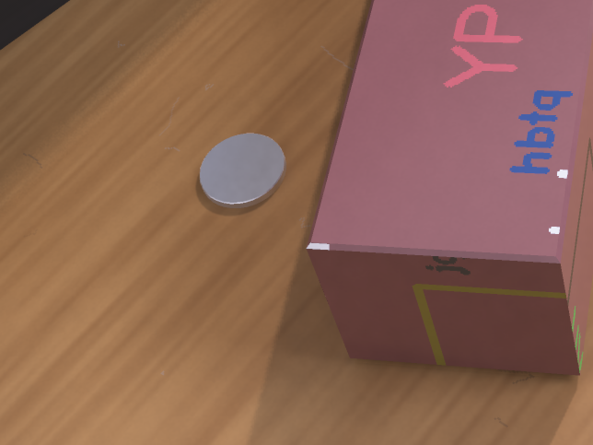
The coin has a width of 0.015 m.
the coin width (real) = 0.015 m.
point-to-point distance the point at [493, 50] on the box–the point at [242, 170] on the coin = 0.058 m.
